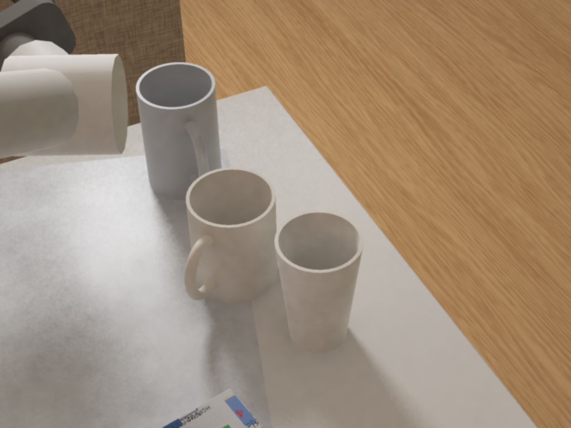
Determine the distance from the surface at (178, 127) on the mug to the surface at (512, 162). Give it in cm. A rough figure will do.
I'd say 116 centimetres.
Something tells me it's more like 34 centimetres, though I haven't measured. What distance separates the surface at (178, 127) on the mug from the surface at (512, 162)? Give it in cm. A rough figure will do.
~116 centimetres
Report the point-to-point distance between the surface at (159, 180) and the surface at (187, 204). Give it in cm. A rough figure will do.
roughly 14 centimetres
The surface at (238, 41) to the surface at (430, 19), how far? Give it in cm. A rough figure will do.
It's about 45 centimetres.
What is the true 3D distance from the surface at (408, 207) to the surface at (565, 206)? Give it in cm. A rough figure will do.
29 centimetres or so.
